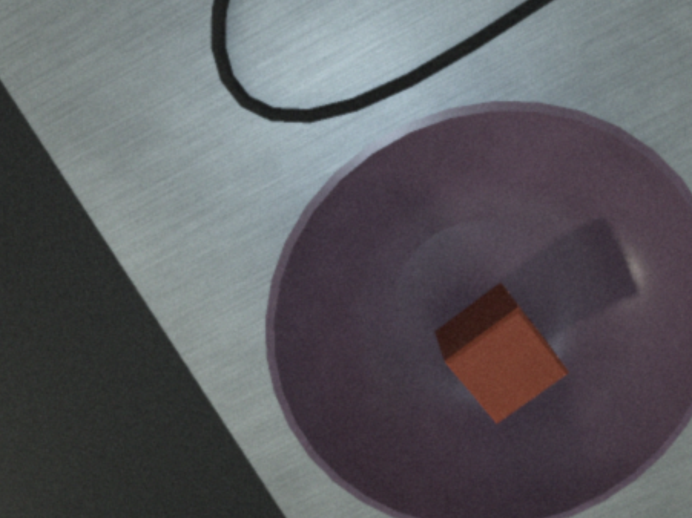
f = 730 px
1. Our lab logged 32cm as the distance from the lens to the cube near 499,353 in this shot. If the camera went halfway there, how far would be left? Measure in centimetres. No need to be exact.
That would be 16cm.
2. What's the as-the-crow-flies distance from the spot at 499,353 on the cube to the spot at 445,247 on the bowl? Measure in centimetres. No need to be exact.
It comes to 6cm.
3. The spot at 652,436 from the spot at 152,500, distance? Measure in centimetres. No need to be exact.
It comes to 26cm.
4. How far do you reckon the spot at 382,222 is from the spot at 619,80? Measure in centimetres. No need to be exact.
Straight line: 13cm.
